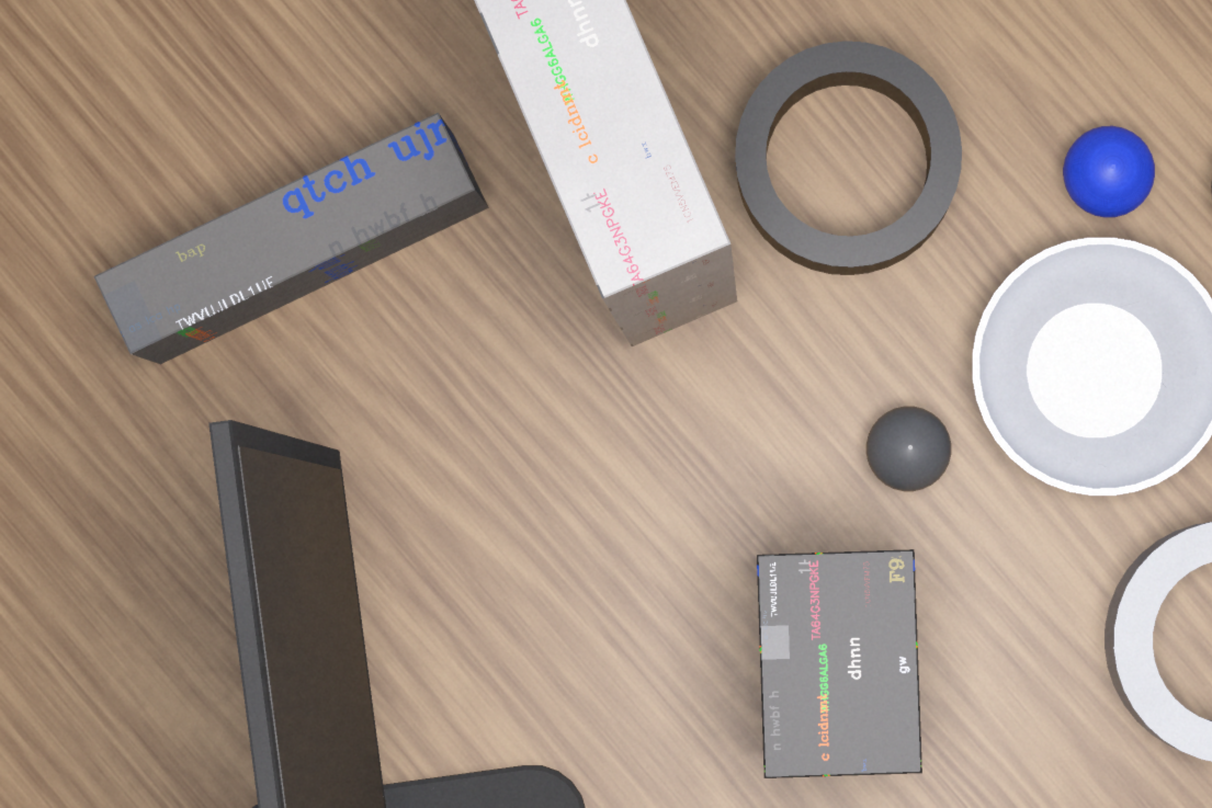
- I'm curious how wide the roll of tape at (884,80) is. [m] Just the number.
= 0.1
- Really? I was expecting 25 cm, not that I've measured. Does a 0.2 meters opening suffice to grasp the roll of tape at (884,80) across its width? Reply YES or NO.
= YES
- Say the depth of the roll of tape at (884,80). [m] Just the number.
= 1.67
